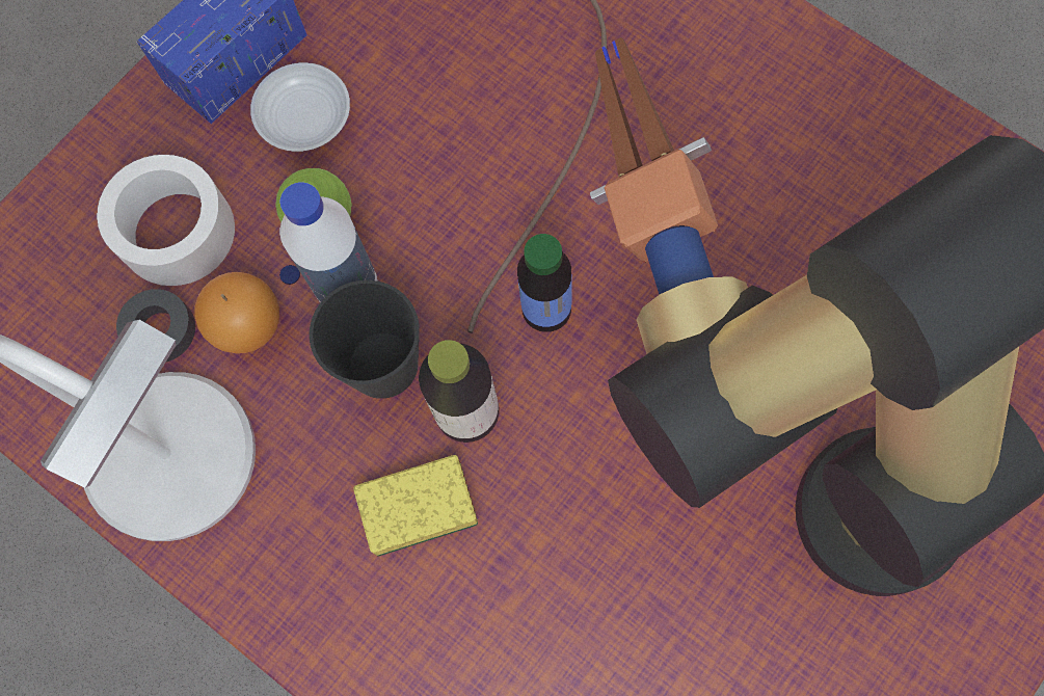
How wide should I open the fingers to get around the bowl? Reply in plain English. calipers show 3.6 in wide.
From what you told me, 3.6 in.

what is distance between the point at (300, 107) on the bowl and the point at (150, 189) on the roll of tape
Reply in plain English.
6.3 in

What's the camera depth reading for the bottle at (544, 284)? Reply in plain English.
34.7 in from the camera.

